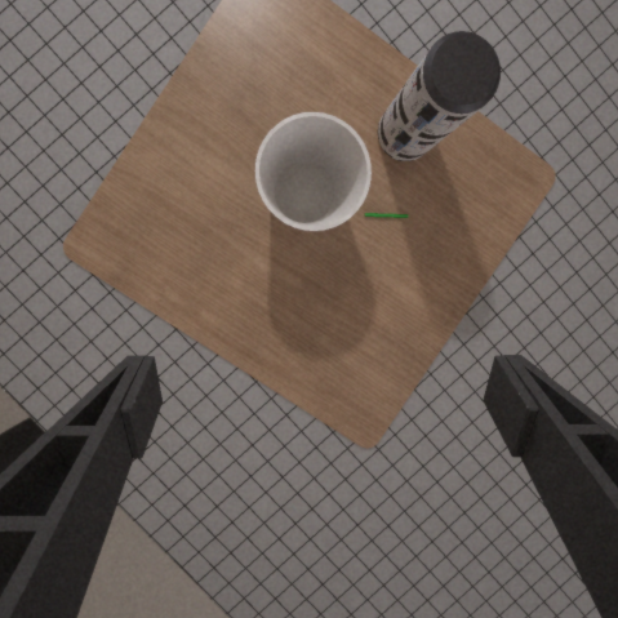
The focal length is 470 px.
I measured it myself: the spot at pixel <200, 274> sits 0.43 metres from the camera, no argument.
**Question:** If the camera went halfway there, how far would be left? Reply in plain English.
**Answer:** That comes to 0.215 metres.

